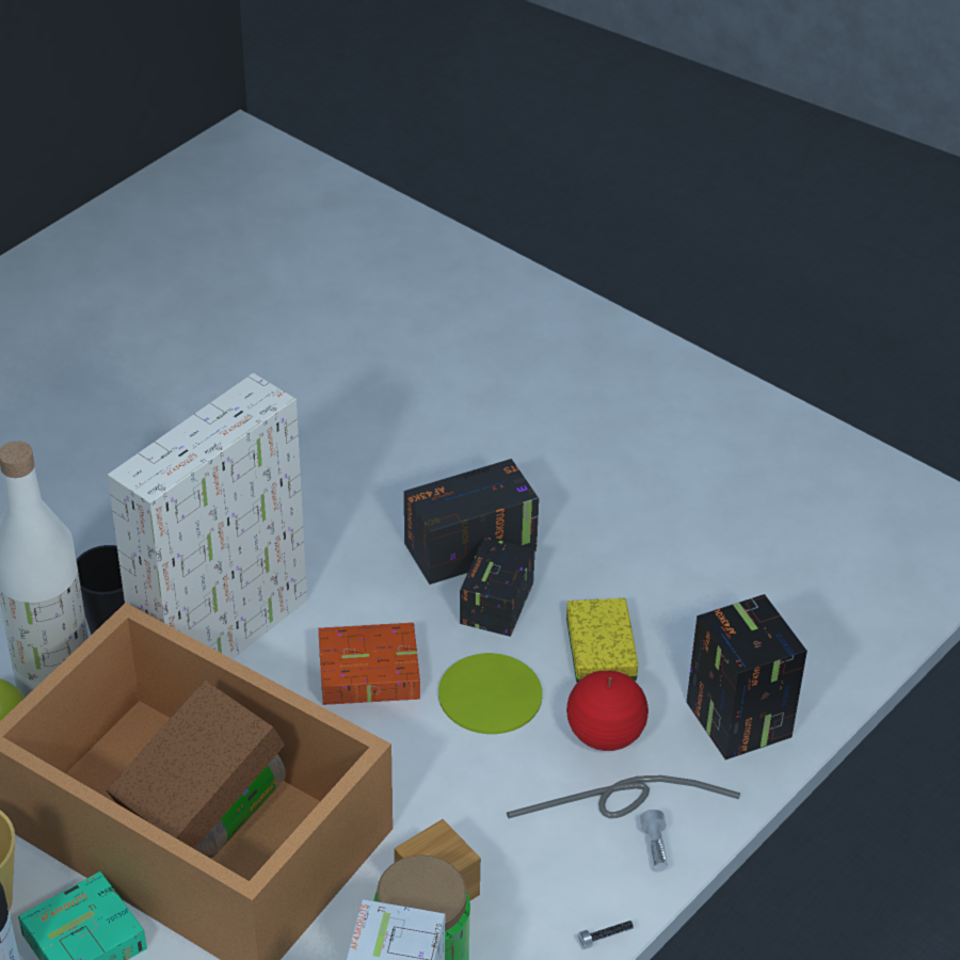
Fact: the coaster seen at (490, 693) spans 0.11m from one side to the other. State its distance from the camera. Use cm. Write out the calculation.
True size ≈ 11.0 cm (your figure)
Endpoints: (438, 693), (542, 693)
Size in the image = 542 - 438 = 104 px
Focal length ≈ 2200 px
Distance from the camera = focal length · true size / size in the image = 2200 · 11.0 / 104 = 232.7 cm
